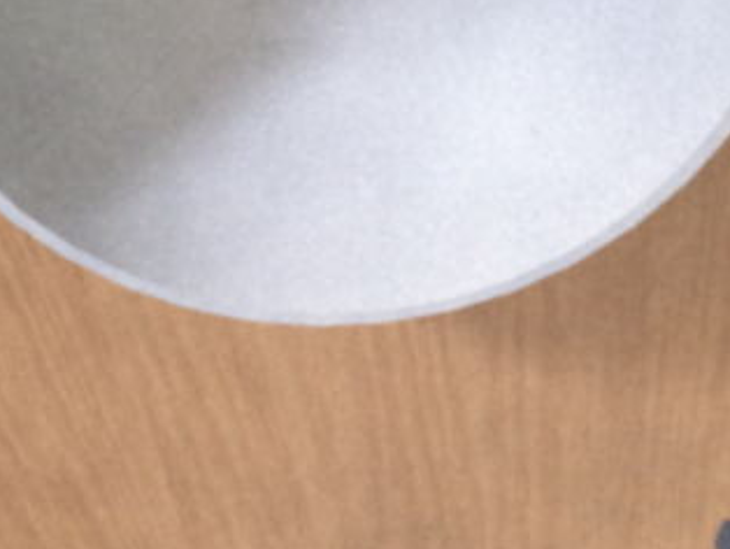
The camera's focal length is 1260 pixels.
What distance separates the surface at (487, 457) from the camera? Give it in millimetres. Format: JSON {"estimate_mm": 332}
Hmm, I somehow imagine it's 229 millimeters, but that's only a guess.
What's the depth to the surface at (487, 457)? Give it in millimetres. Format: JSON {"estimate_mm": 332}
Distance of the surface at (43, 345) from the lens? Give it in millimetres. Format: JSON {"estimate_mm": 300}
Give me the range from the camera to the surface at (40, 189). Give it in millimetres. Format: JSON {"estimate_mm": 217}
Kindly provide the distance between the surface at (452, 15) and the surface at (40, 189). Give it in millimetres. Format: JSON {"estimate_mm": 82}
